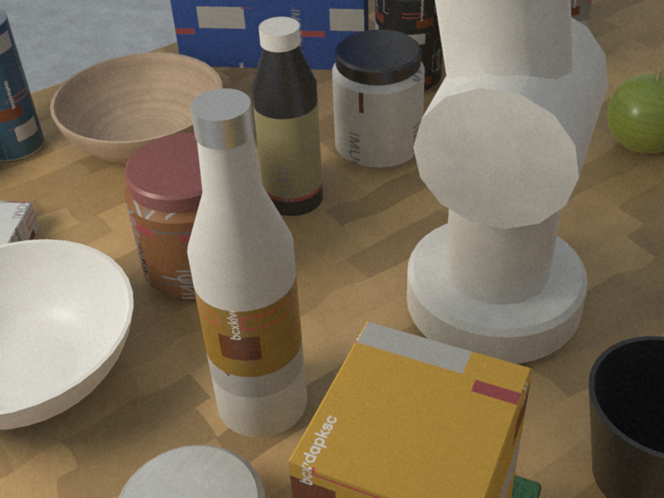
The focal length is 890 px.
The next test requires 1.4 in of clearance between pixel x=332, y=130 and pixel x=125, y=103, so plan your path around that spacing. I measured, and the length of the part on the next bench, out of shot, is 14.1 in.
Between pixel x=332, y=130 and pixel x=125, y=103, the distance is 8 in.
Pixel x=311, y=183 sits 28.5 in from the camera.
